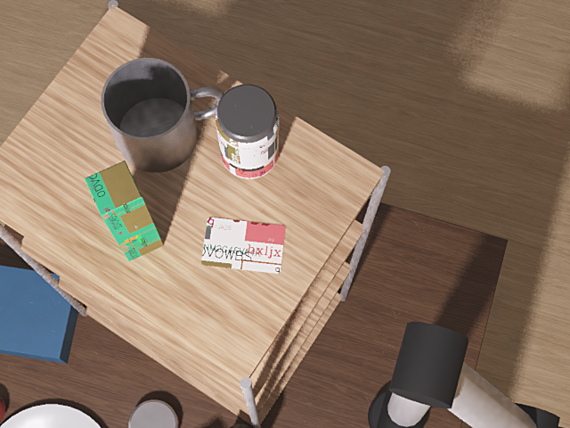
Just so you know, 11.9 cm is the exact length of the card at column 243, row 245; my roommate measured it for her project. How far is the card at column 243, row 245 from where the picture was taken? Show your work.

Real size ≈ 11.9 cm (given)
Endpoints: (204, 241), (282, 249)
Size in pixels = √((282 − 204)² + (249 − 241)²) = 78 px
Focal length ≈ 960 px
Depth = focal length × real size ÷ size in pixels = 960 × 11.9 ÷ 78 = 146.5 cm
